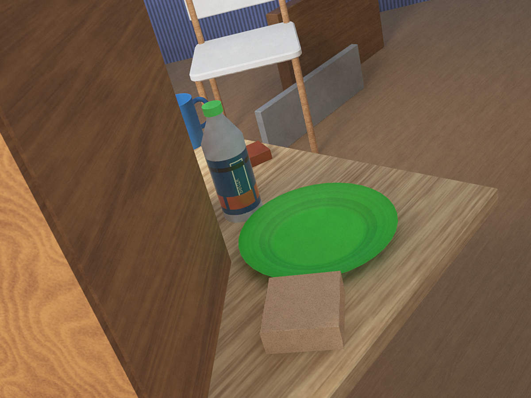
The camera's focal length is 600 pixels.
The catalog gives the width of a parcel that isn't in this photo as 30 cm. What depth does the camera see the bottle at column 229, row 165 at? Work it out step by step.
Real size ≈ 19.9 cm
Opposite edges: (209, 101), (247, 219)
Size in the image = √((247 − 209)² + (219 − 101)²) = 124 px
Distance from the camera = focal length × real size ÷ size in the image = 600 × 19.9 ÷ 124 = 96.3 cm
